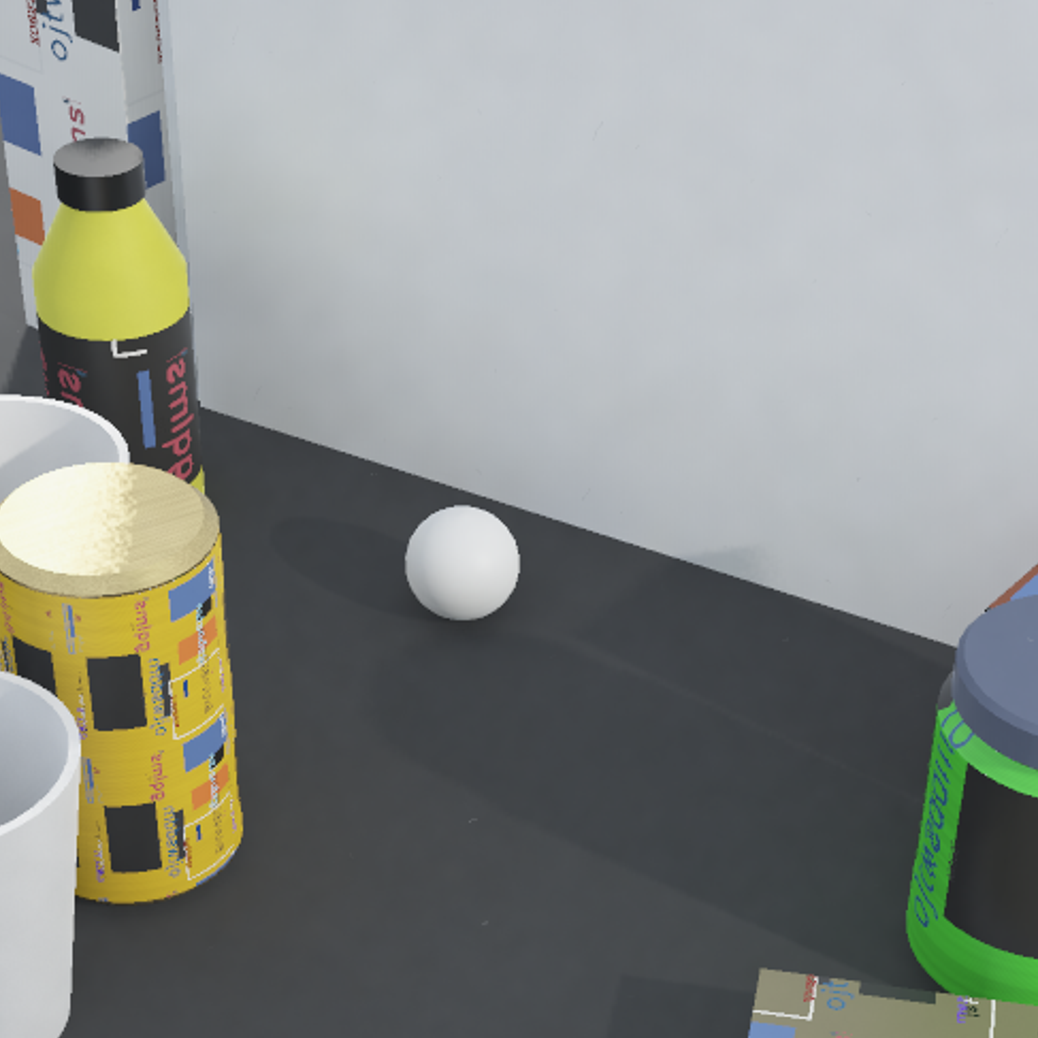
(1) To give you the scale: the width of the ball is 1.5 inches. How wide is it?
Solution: 1.5 inches wide.
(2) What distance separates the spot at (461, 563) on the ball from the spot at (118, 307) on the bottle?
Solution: I get 5.9 inches.
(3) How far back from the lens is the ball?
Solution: That's 34.9 inches.
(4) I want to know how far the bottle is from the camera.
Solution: The depth is 34.8 inches.
